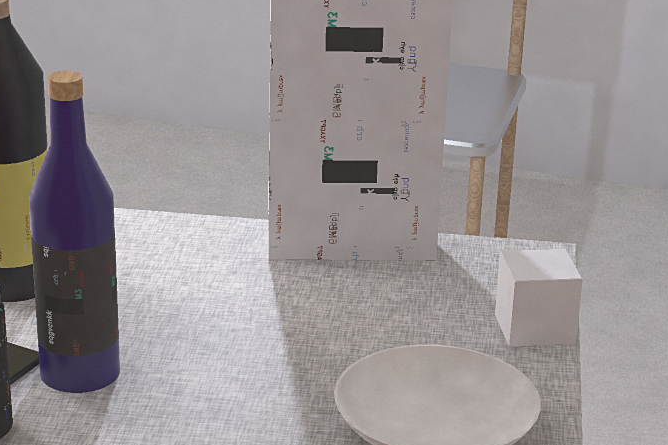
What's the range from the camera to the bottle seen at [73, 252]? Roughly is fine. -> 1.5m
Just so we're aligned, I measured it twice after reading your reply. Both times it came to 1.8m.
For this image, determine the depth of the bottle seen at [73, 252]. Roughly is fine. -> 1.8m
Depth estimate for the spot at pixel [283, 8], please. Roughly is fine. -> 2m
